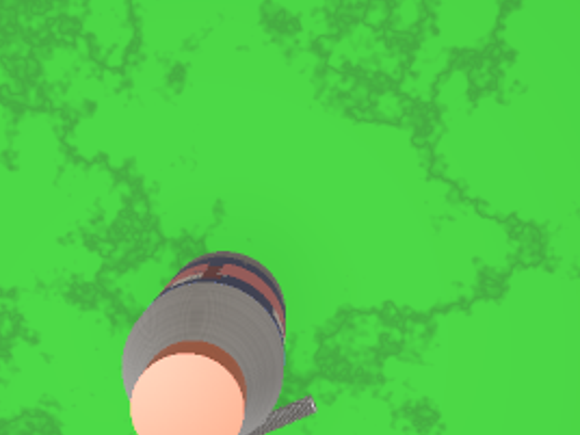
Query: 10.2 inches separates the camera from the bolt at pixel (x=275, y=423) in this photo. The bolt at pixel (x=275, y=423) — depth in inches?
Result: 10.2 inches
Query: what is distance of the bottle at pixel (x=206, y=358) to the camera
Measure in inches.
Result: 6.6 inches
